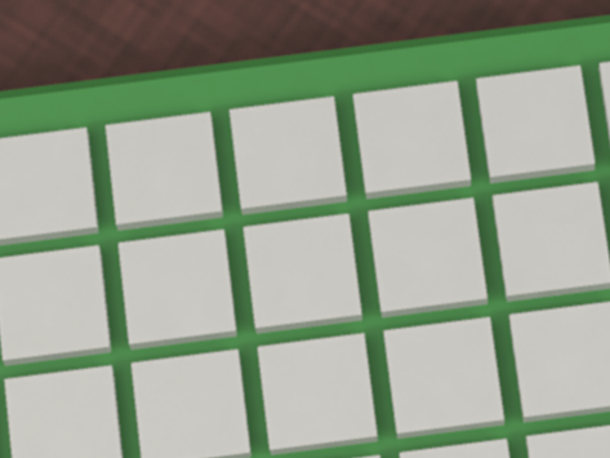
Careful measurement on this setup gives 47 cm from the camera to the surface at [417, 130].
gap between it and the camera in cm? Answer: 47 cm.
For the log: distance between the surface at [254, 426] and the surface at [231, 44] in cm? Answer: 5 cm.
